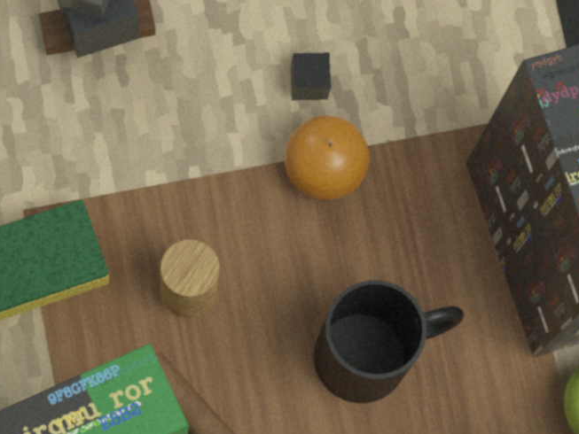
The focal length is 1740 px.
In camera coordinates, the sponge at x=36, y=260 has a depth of 1.31 metres.
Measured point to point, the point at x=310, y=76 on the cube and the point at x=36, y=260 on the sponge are 0.26 metres apart.
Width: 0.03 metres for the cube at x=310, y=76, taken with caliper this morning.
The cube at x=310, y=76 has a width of 0.03 metres.
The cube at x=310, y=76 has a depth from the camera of 1.34 metres.
